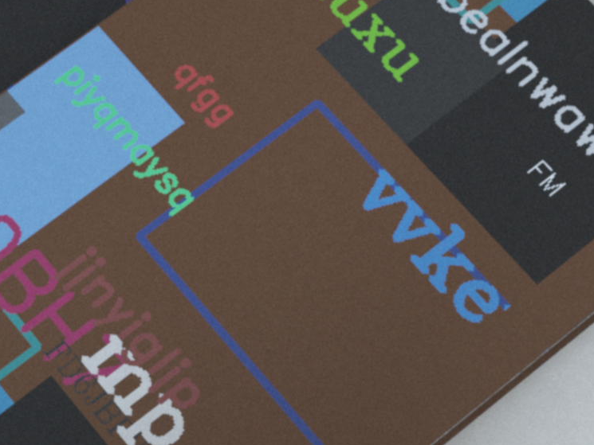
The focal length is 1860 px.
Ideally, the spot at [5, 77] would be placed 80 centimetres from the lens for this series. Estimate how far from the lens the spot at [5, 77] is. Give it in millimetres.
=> ~451 millimeters
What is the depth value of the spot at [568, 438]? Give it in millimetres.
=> ~413 millimeters
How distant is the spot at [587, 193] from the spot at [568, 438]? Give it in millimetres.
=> ~56 millimeters
